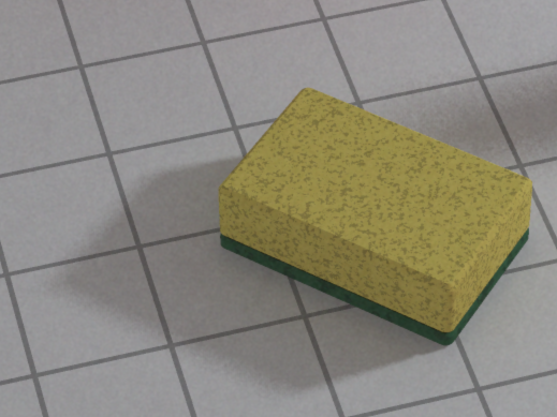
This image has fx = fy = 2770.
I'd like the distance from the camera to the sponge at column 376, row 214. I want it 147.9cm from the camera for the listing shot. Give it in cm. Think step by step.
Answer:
Actual span ≈ 9.9 cm
Endpoints: (245, 155), (504, 270)
Span in pixels = √((504 - 245)² + (270 - 155)²) = 283 px
Depth = focal length · actual span / span in pixels = 2770 · 9.9 / 283 = 96.9 cm
